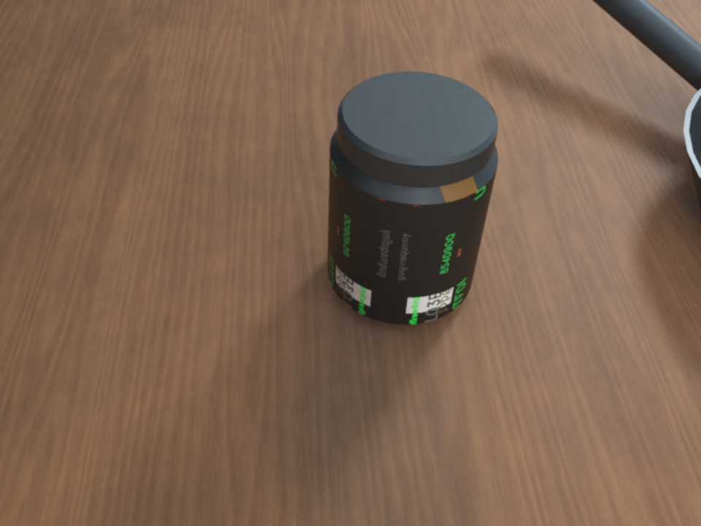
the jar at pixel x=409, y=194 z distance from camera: 31.6 cm.
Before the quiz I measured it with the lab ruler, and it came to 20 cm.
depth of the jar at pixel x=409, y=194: 20 cm.
